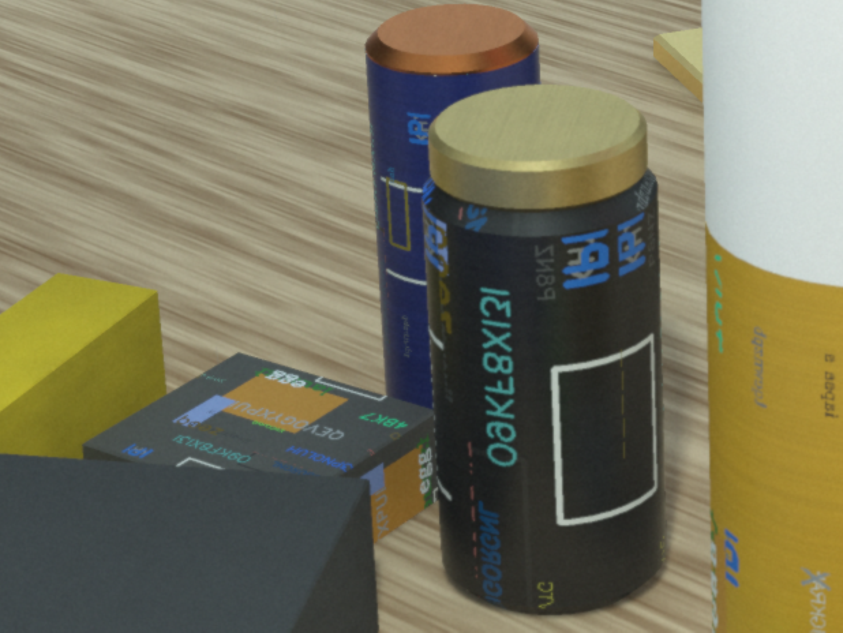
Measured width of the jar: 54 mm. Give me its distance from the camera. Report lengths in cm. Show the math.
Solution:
Physical size ≈ 5.4 cm (your figure)
Opposite edges: (429, 352), (660, 347)
Size in pixels = √((660 − 429)² + (352 − 347)²) = 231 px
Focal length ≈ 3360 px
Depth = focal length × physical size / size in pixels = 3360 × 5.4 / 231 = 78.5 cm
